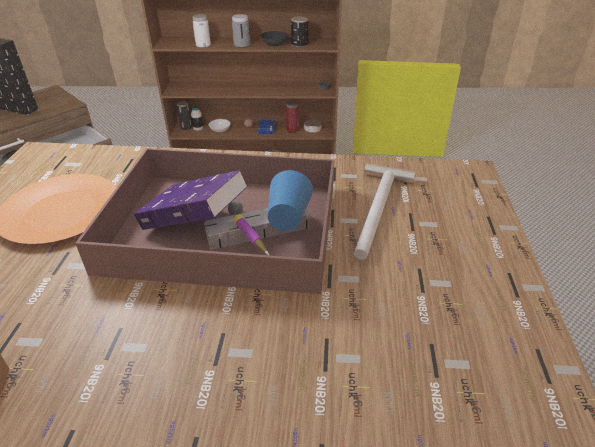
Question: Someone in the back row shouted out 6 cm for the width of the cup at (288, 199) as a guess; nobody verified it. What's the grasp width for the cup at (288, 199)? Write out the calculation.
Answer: Depth ≈ 82.7 cm
Endpoints: (269, 199), (308, 202)
Apparent size = √((308 - 269)² + (202 - 199)²) = 39 px
Focal length ≈ 480 px
Actual size = depth × apparent size / focal length = 82.7 × 39 / 480 = 6.7 cm
